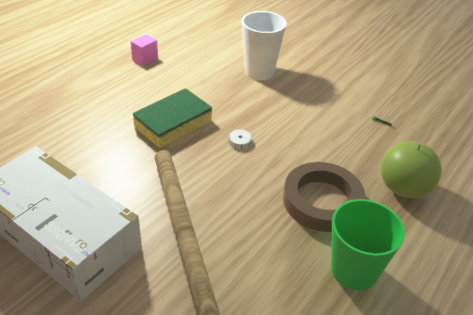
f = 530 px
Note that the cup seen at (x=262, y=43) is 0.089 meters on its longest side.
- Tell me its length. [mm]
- 89 mm.
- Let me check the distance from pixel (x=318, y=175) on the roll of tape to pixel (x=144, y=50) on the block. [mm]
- 300 mm
